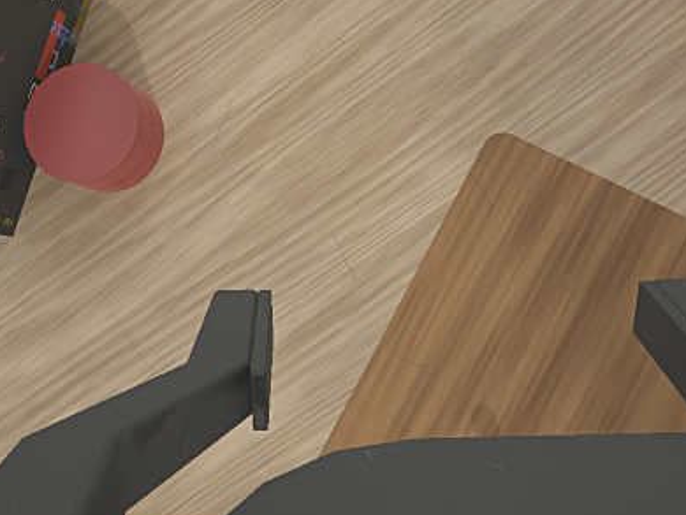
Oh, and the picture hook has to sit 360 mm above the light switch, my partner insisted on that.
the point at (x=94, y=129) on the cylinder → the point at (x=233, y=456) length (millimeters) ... 148
